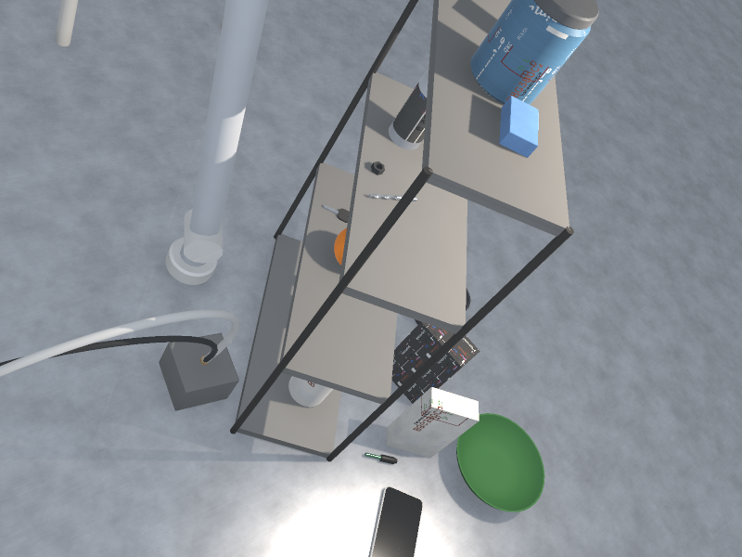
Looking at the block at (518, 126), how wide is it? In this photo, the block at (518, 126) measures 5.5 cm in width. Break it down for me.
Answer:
True span ≈ 5.5 cm (your figure)
Answer: 5.5 cm
